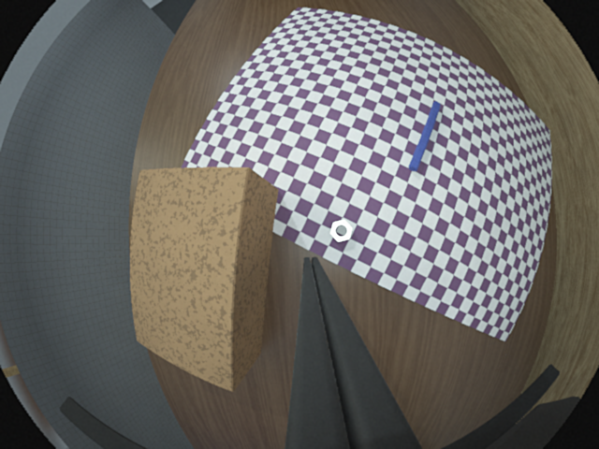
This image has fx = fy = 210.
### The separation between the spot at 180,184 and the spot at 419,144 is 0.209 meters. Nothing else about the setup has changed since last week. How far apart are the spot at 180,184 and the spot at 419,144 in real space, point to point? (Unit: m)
0.209

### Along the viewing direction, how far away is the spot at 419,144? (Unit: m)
0.162

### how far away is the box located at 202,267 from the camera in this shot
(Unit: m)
0.125

